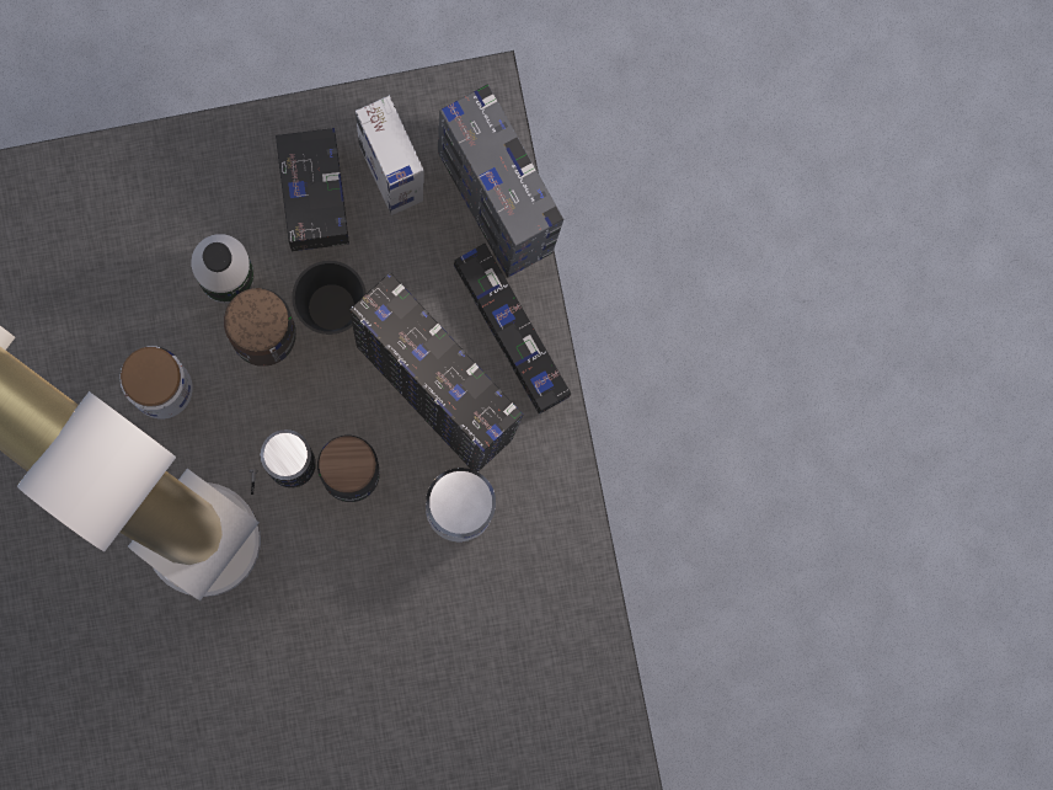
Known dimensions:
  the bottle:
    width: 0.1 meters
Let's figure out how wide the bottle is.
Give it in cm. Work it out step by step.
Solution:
Real size ≈ 10.0 cm (given)
Answer: 10.0 cm
